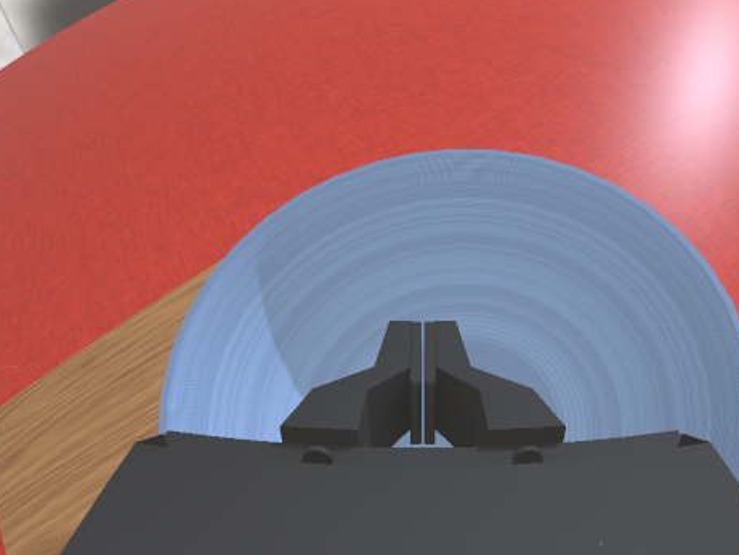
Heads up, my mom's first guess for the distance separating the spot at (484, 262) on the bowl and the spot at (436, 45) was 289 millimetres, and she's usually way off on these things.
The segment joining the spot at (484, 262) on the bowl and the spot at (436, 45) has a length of 235 millimetres.
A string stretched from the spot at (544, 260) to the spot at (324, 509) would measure 164 millimetres.
